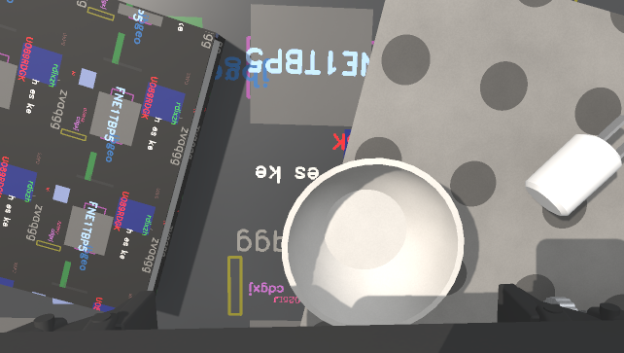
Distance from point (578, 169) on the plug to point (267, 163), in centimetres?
About 15.9 centimetres apart.
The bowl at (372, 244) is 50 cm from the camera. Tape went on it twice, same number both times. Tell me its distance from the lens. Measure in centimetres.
That's 50 centimetres.
